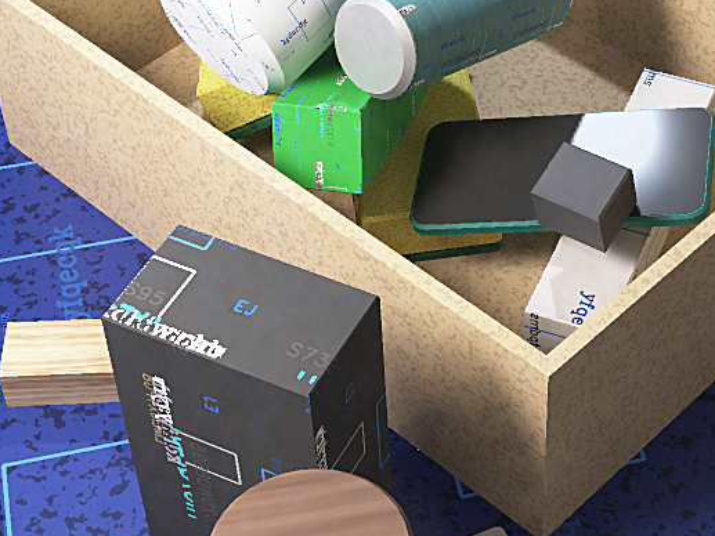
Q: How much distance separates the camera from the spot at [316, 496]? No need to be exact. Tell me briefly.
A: Approximately 70 centimeters.
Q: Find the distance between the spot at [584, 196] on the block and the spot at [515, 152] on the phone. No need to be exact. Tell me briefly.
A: roughly 8 centimeters
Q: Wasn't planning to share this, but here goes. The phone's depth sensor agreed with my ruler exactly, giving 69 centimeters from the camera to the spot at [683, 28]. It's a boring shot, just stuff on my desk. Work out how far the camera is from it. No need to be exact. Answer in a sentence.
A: The camera is 69 centimeters from the spot at [683, 28].
